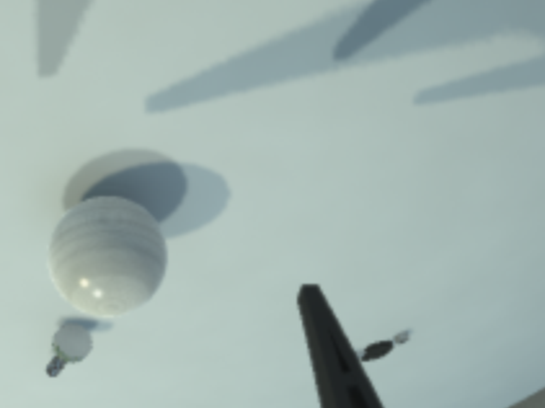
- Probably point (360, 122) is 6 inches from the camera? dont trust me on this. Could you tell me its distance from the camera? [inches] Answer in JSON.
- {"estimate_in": 7}
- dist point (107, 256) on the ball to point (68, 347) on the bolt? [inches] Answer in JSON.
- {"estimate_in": 3.9}
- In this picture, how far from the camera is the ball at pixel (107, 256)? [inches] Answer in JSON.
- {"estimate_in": 5.7}
